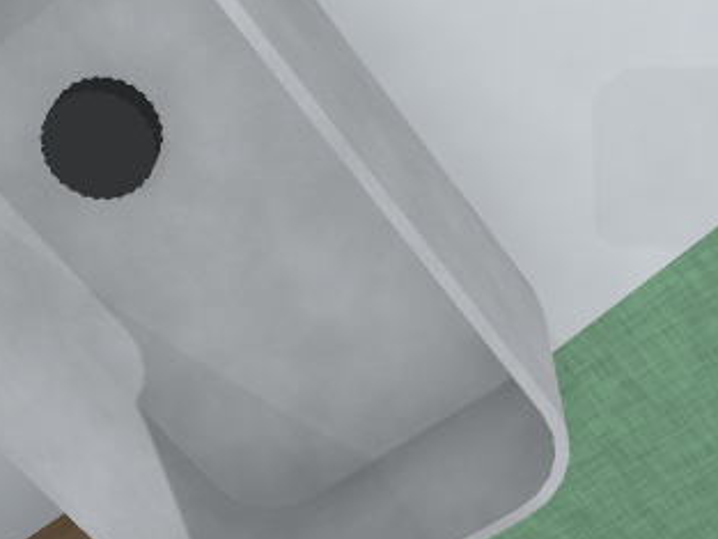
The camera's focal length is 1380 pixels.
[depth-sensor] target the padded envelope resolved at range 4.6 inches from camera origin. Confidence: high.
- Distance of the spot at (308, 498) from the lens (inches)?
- approx. 18.5 inches
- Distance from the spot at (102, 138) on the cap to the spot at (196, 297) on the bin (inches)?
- approx. 2.5 inches
